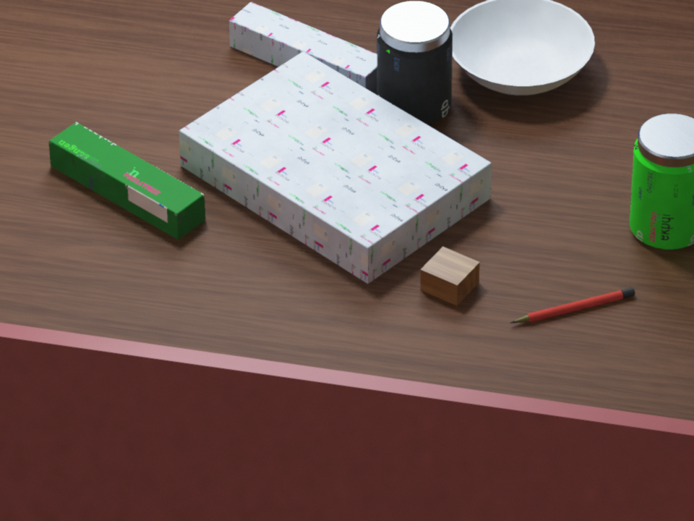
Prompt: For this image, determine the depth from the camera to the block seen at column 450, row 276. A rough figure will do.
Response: Its depth is about 374 centimeters.

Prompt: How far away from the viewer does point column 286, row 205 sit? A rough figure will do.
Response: Somewhere near 381 centimeters.

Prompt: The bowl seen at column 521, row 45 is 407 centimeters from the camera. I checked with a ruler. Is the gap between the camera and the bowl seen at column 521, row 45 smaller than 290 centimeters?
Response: Nope.

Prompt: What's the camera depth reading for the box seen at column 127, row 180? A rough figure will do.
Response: That's 384 centimeters.

